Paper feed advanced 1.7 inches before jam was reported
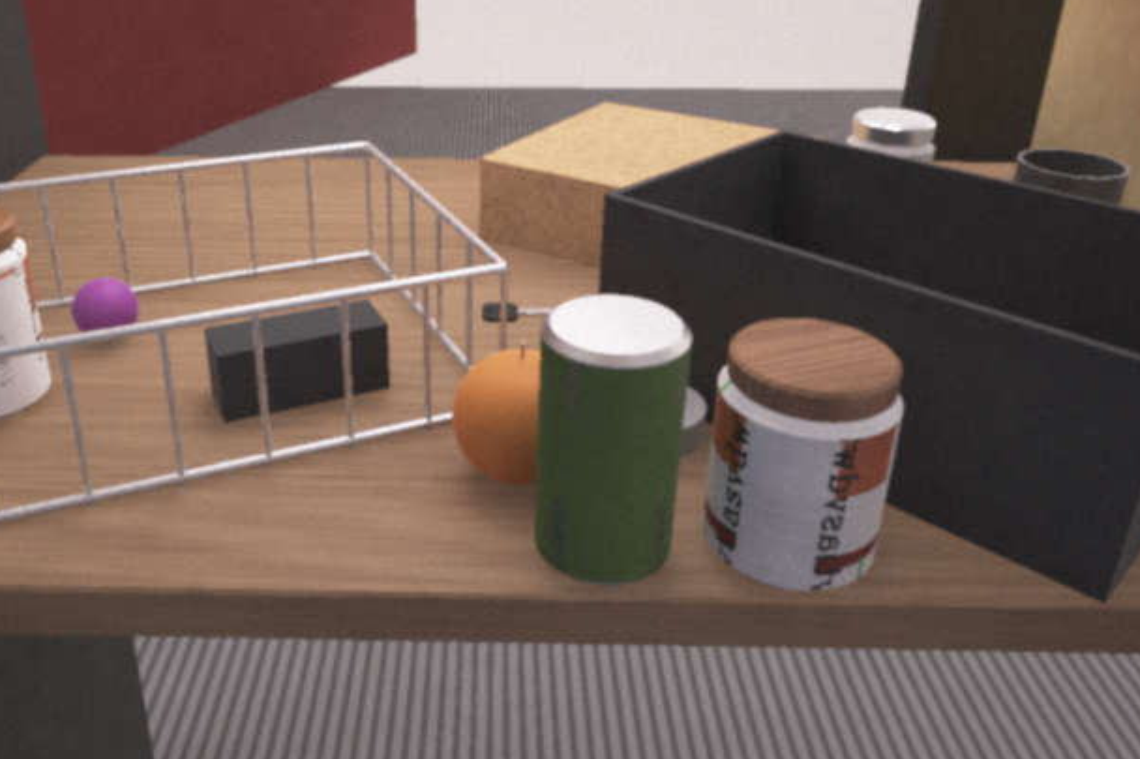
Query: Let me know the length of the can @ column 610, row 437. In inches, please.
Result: around 5.2 inches
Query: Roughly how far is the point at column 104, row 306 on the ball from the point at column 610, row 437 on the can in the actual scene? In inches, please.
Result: around 15.2 inches
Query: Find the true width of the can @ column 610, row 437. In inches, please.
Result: around 2.5 inches
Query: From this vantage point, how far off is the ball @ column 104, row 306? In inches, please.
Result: around 26.7 inches
